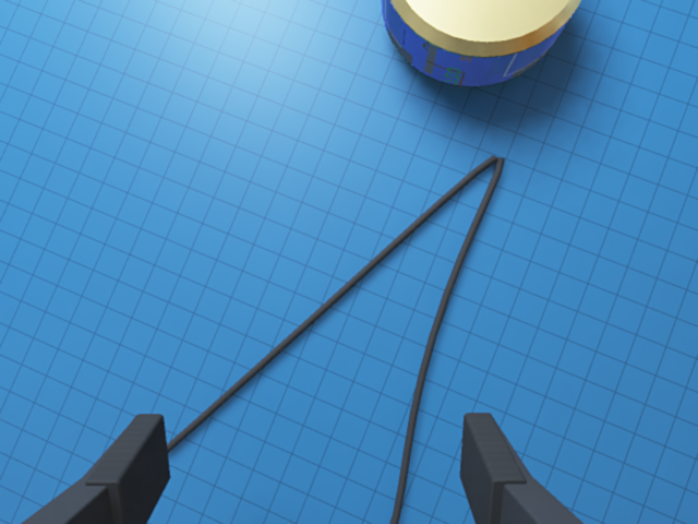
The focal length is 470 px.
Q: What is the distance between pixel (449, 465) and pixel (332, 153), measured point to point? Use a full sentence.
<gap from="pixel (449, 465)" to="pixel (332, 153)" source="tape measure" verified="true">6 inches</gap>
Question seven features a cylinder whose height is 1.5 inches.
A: A straight line from pixel (449, 465) to pixel (332, 153) would be 6 inches long.
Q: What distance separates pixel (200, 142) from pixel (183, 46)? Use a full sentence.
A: Pixel (200, 142) and pixel (183, 46) are 2 inches apart.
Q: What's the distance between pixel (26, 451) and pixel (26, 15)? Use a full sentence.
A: Between pixel (26, 451) and pixel (26, 15), the distance is 8 inches.
